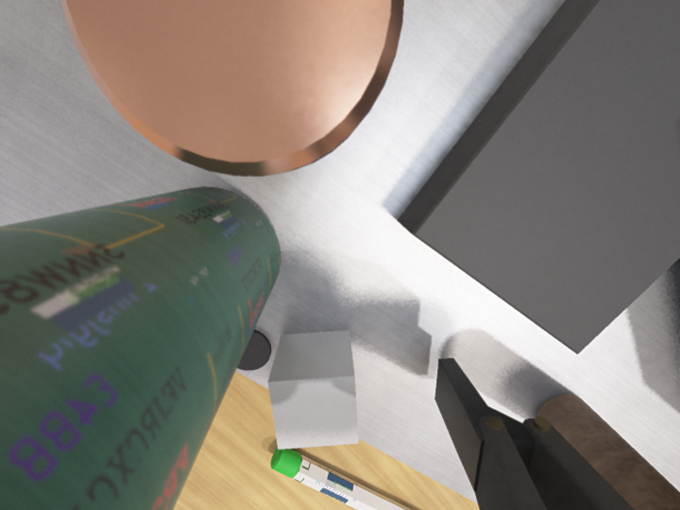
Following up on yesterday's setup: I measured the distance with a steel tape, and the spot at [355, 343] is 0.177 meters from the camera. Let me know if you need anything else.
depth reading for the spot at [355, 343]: 0.177 meters
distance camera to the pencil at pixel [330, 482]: 0.194 meters
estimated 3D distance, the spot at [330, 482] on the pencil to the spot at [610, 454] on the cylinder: 0.152 meters
